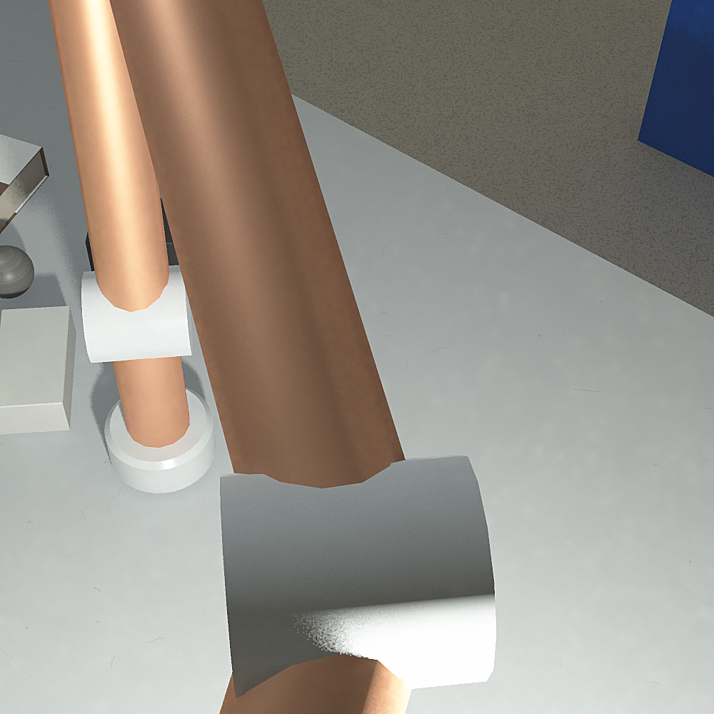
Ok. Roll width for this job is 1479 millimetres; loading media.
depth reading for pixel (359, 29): 2627 millimetres
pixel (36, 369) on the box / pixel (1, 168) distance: 212 millimetres
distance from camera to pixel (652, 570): 805 millimetres
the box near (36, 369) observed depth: 862 millimetres
